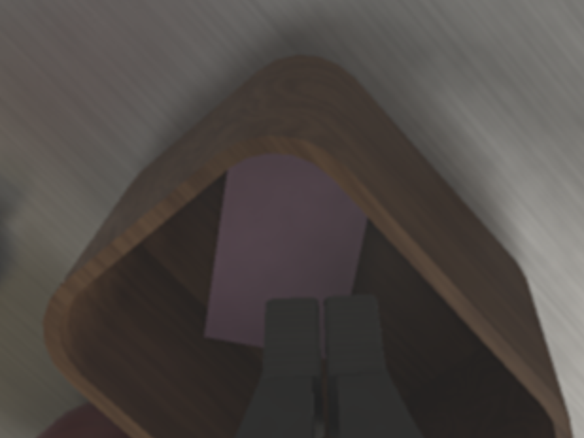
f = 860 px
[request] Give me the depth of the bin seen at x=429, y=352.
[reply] 26.8 centimetres.
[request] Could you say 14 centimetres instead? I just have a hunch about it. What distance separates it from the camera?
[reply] 26.8 centimetres.
